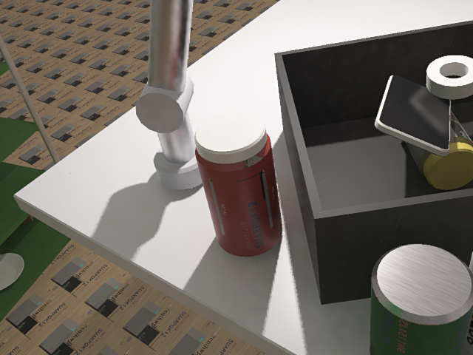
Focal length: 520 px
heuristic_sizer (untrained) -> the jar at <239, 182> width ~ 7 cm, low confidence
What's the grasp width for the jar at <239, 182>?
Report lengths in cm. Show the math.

Distance ~ 52.3 cm
Endpoints: (204, 192), (275, 175)
Size in the image = sqrt((275 - 204)**2 + (192 - 175)**2) = 73 px
Real size = distance * size in the image / focal length = 52.3 * 73 / 520 = 7.3 cm
